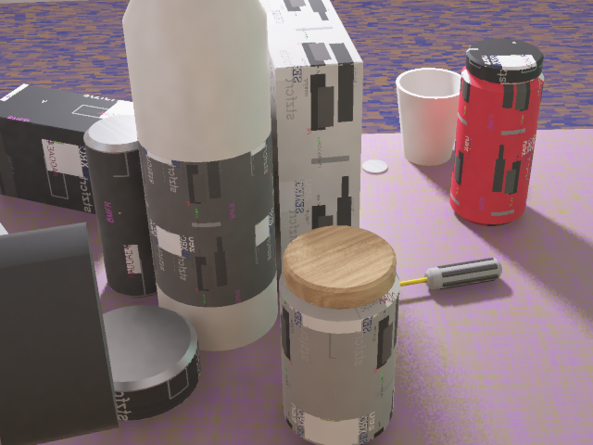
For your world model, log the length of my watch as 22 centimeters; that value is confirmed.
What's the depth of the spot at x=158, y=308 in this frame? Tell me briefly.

Estimated at 63.6 centimeters.

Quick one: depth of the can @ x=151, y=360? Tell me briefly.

Around 59.2 centimeters.

